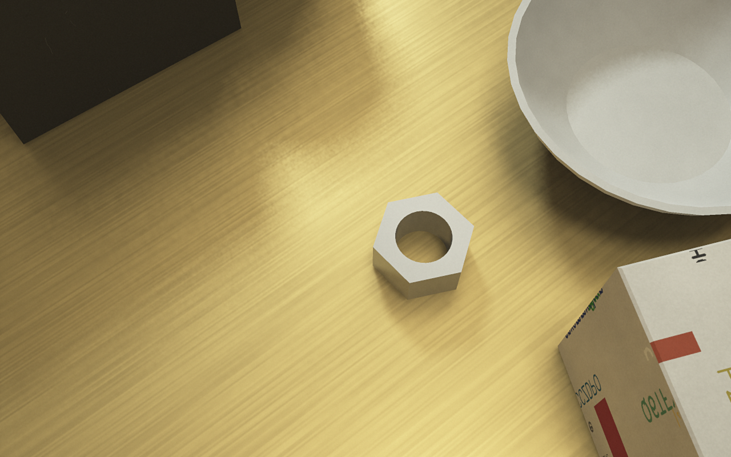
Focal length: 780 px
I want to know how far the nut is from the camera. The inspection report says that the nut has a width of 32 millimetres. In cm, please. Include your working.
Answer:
Real size ≈ 3.2 cm (your figure)
Endpoints: (377, 233), (464, 258)
Apparent size = √((464 - 377)² + (258 - 233)²) = 91 px
Distance = focal length · real size / apparent size = 780 · 3.2 / 91 = 27.4 cm
